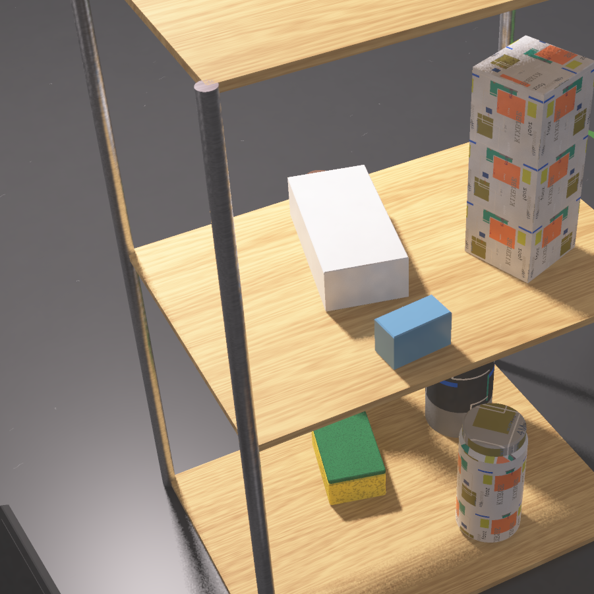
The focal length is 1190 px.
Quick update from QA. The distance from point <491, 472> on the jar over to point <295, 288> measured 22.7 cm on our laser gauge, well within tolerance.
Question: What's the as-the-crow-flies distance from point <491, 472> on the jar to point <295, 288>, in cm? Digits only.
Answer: 22.7

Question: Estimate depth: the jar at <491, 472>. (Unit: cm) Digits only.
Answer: 94.9

